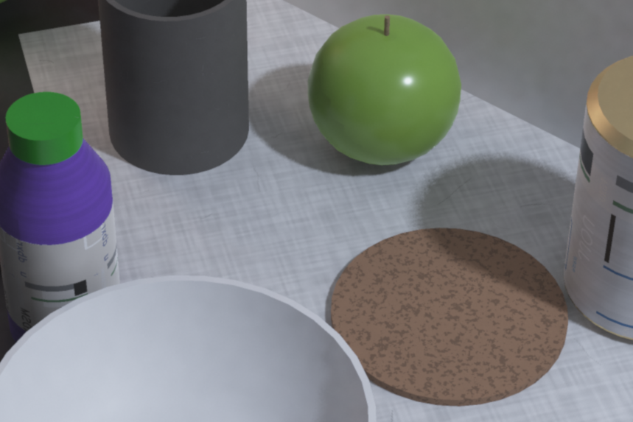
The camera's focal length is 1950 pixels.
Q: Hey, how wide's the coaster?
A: around 10.4 centimetres
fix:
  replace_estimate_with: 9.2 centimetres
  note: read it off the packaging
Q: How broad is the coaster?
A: 9.2 centimetres
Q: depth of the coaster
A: around 76 centimetres
